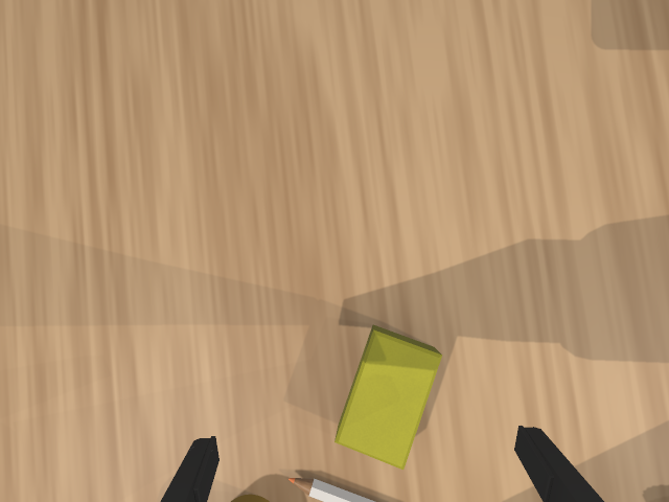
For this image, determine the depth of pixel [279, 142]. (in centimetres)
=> 18
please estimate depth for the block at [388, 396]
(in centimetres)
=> 15
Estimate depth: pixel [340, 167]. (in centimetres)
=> 18
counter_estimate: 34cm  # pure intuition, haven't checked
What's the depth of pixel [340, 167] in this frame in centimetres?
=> 18
